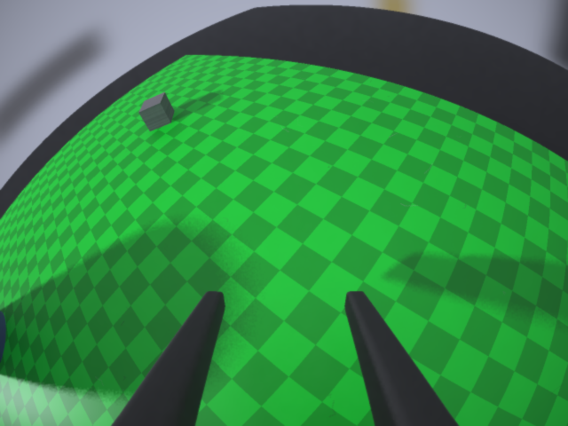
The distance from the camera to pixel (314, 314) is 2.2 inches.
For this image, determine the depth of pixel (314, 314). 2.2 inches
